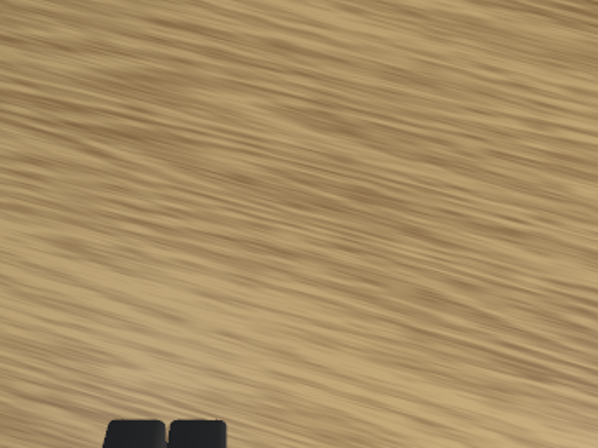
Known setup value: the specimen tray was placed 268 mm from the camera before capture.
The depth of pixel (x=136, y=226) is 139 mm.
